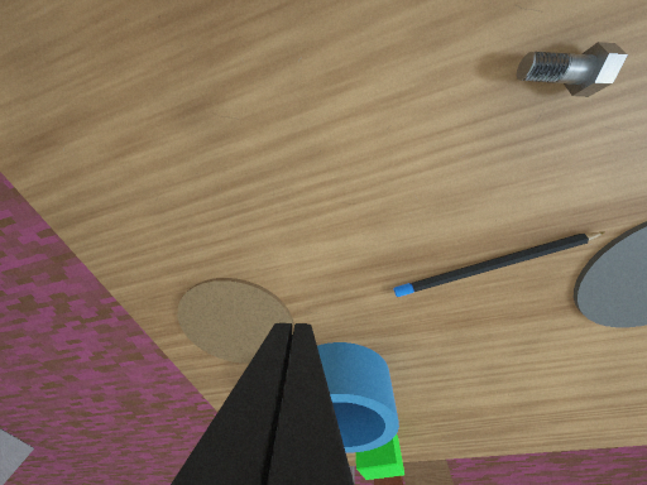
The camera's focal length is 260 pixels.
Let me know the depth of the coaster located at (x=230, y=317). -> The camera is 22.5 cm from the coaster located at (x=230, y=317).
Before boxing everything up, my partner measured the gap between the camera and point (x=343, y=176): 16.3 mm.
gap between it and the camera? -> It looks closer to 16.3 cm, so I'd double-check that 16.3 mm.
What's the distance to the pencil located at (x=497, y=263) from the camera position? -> That's 18.1 cm.
